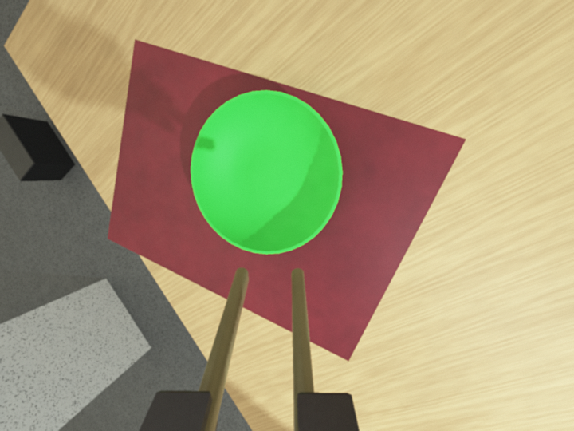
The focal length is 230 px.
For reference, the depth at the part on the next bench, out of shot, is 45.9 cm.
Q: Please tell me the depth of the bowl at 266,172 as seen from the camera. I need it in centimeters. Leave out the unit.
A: 28
